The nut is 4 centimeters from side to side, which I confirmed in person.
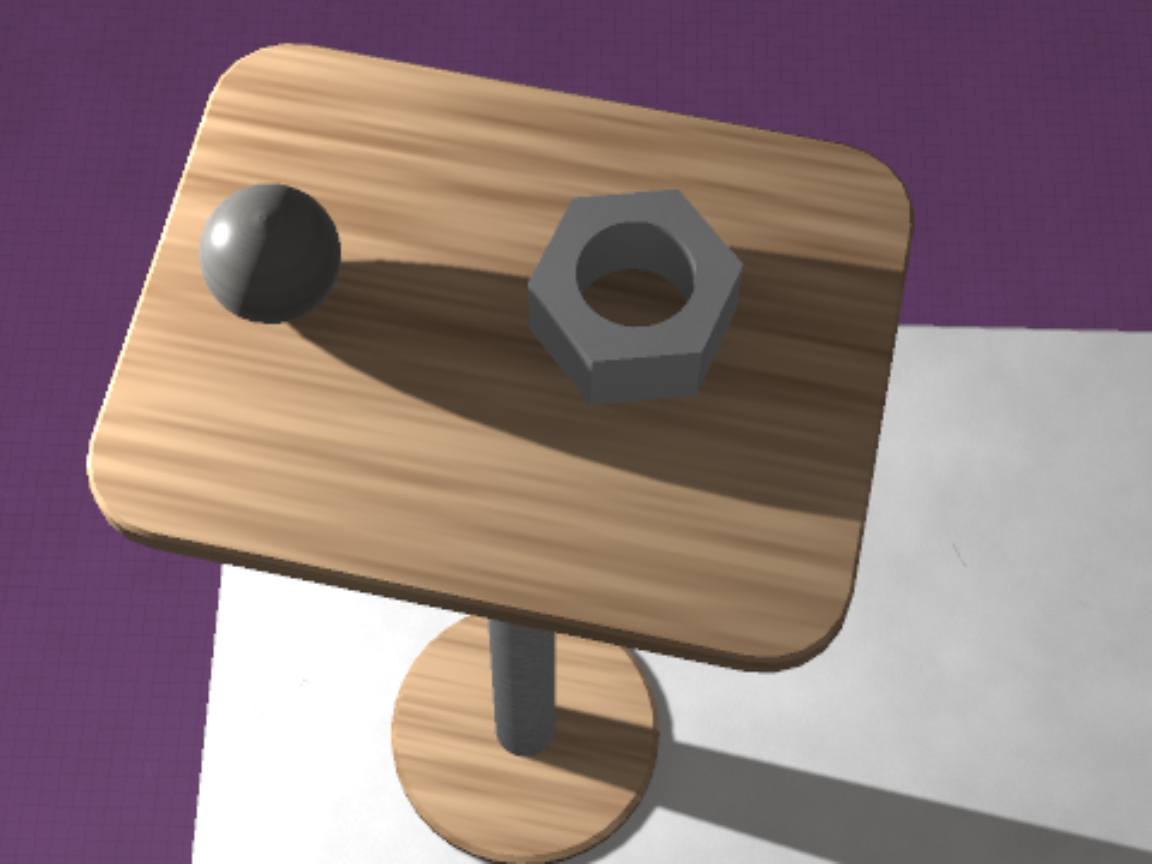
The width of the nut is 4 centimeters.
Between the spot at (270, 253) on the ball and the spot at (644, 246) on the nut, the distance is 7 centimeters.
